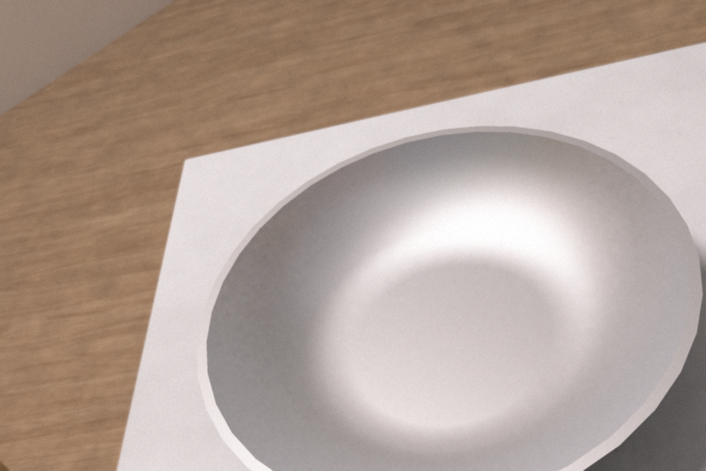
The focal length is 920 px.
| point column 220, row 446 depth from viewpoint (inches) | 11 |
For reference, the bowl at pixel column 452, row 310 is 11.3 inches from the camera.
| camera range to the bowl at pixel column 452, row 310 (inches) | 11.3 |
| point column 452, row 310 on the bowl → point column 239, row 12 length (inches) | 89.3 |
